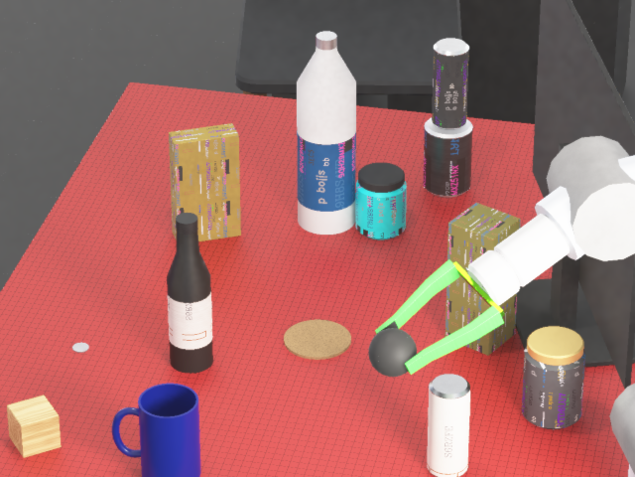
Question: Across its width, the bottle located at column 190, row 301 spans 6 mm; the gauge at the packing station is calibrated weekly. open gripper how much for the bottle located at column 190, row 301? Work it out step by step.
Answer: 6 mm can't be right, so I'll go by the picture.
Depth ≈ 336.2 cm
Edges: (168, 293), (210, 292)
Apparent size = √((210 - 168)² + (293 - 292)²) = 42 px
Focal length ≈ 2480 px
True size = depth · apparent size / focal length = 336.2 · 42 / 2480 = 5.7 cm
